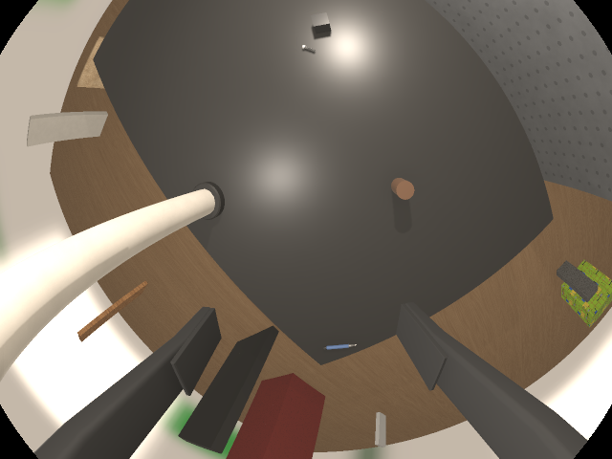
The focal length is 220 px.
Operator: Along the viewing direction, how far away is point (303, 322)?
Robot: Maybe 21.7 in.
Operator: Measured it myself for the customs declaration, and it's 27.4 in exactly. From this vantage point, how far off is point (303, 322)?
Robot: That's given as 27.4 in.
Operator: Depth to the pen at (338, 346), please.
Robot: The depth is 27.1 in.
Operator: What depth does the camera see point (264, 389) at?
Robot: The camera is 102.9 in from point (264, 389).
